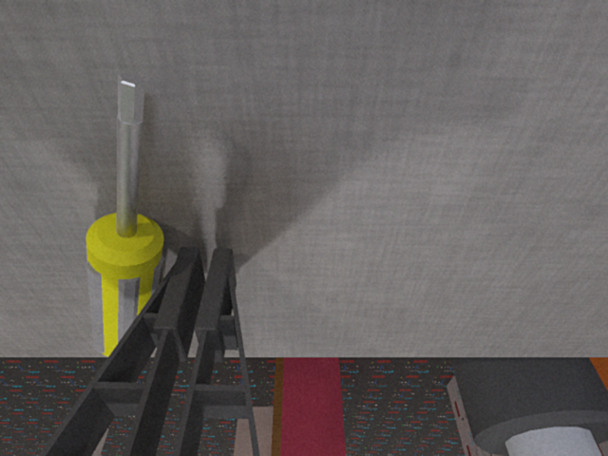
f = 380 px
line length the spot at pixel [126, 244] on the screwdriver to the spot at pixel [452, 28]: 4.1 inches
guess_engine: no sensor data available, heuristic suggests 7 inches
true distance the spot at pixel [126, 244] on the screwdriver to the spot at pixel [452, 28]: 4.1 inches
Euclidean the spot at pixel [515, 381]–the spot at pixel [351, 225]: 7.3 inches
